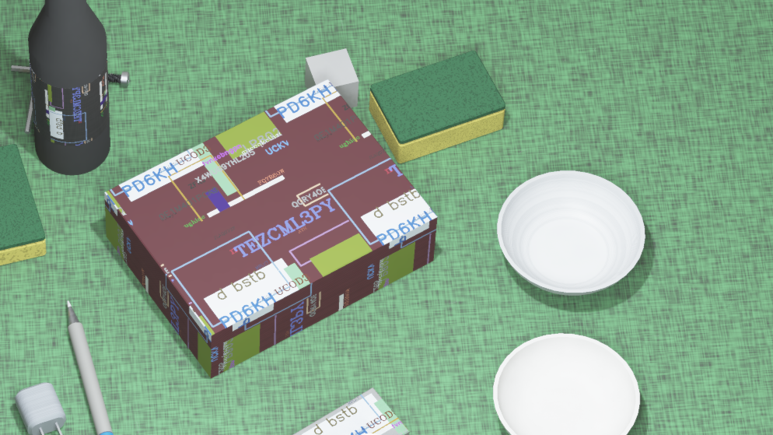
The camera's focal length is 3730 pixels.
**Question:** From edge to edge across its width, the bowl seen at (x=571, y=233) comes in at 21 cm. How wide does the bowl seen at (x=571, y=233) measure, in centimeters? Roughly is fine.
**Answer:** 21 cm

